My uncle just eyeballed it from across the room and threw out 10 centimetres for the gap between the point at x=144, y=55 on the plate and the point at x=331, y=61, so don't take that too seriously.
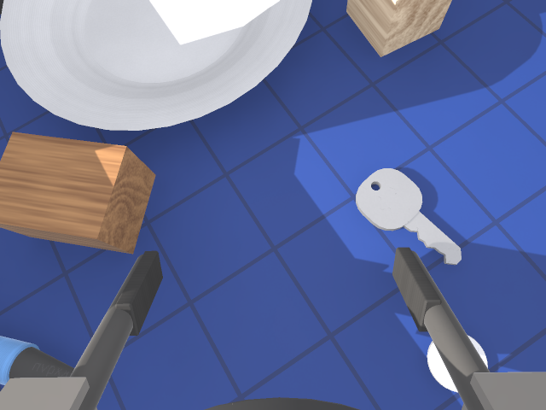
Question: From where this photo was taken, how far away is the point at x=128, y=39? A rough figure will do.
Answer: Roughly 18 centimetres from the viewpoint.

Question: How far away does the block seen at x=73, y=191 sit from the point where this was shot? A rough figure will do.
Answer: Roughly 13 centimetres from the viewpoint.

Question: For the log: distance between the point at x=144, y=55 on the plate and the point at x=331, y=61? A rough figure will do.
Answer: 9 centimetres or so.

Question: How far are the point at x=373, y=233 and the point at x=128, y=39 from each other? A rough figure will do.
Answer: Looks like 15 centimetres.

